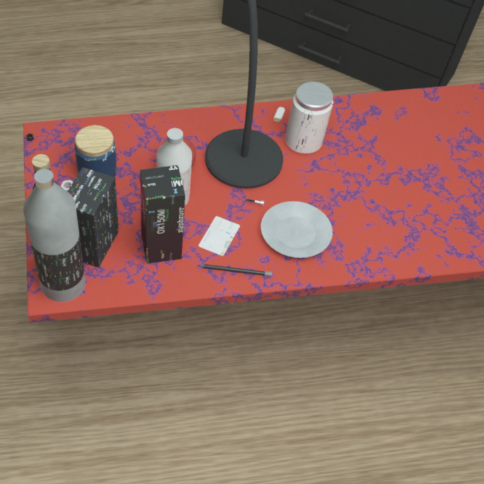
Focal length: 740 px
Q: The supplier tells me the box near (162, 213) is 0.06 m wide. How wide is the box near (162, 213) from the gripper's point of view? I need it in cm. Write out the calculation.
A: True size ≈ 6.0 cm (as stated)
So the width is 6.0 cm.
